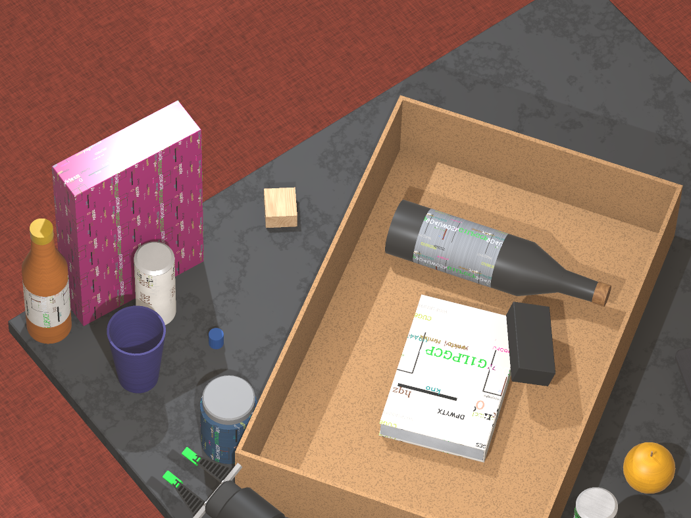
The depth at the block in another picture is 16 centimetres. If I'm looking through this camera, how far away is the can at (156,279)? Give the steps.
Real span ~ 5.2 cm
Edges: (135, 284), (175, 282)
Span in the image = sqrt((175 - 135)**2 + (284 - 282)**2) = 40 px
Focal length ~ 3830 px
Distance = focal length * real span / span in the image = 3830 * 5.2 / 40 = 497.9 cm
